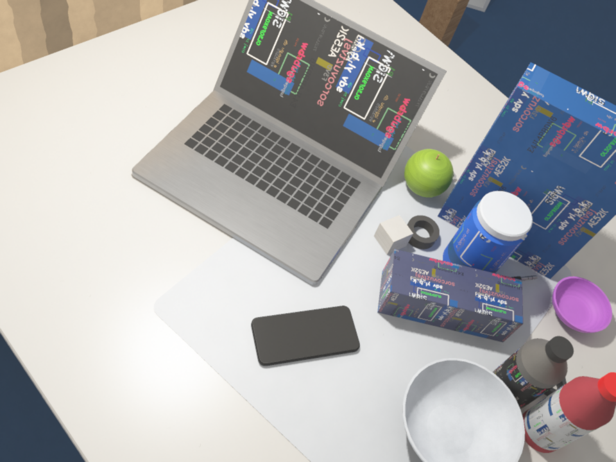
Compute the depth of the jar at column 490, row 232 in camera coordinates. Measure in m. 0.863
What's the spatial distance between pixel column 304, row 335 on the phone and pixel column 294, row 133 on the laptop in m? 0.355
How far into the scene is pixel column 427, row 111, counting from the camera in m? 1.163
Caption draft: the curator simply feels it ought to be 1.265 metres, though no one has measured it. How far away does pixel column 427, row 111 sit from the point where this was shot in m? 1.163
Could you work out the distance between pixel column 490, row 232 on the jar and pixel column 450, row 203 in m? 0.145
